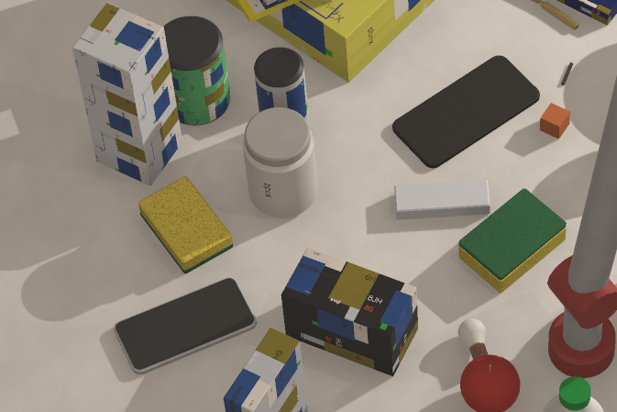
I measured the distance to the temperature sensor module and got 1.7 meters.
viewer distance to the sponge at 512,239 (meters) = 2.8
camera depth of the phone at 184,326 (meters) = 2.8
